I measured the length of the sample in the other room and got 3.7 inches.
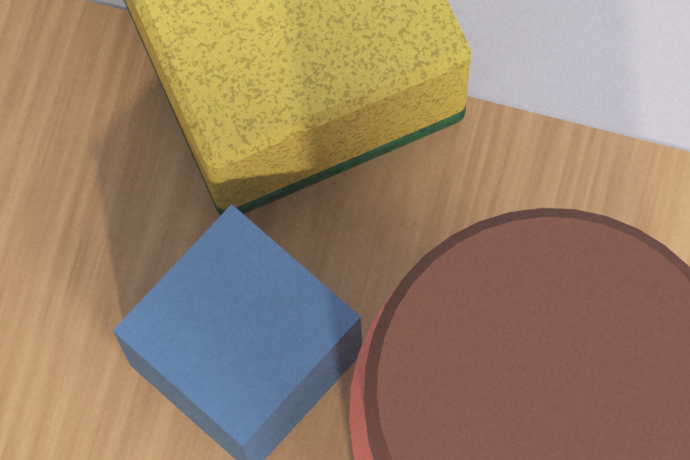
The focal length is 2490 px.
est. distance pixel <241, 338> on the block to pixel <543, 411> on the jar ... 4.2 inches.
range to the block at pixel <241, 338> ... 18.6 inches.
